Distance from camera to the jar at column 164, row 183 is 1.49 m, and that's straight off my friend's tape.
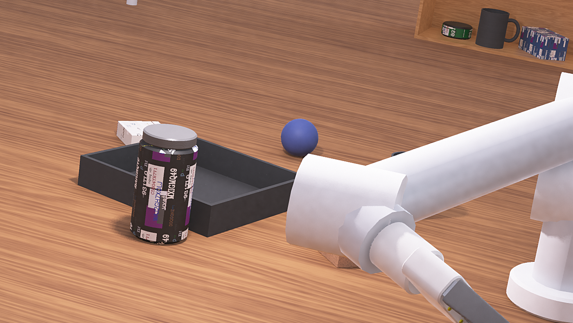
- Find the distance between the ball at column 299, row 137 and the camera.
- 1.92 m
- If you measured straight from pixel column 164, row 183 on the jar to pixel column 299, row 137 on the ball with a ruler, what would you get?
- 0.46 m
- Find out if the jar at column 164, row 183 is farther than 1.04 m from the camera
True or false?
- true
